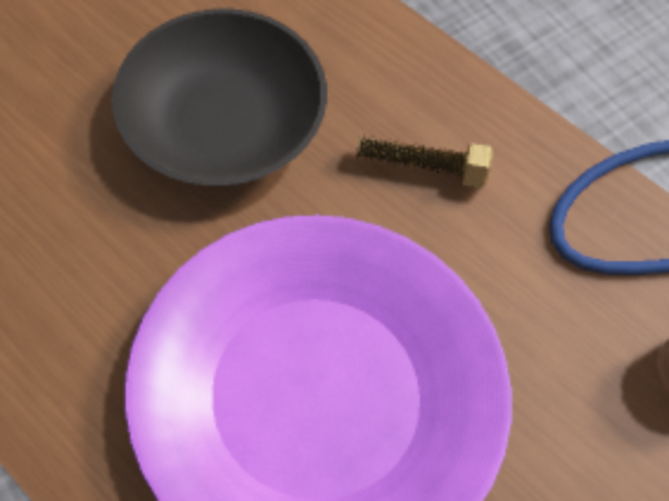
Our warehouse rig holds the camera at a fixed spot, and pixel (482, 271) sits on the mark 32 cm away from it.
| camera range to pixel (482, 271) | 32 cm. |
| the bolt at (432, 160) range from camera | 32.8 cm. |
